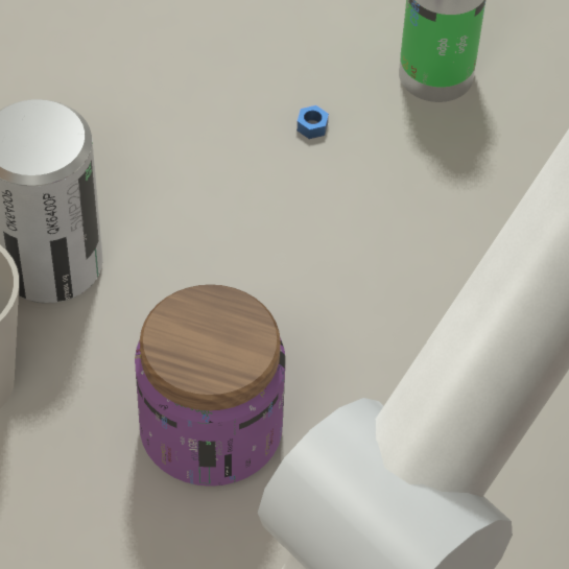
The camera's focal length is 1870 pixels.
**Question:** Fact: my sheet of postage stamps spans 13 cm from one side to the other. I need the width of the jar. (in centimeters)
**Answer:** 8.2 cm

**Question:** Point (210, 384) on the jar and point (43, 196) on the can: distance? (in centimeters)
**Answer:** 15.6 cm

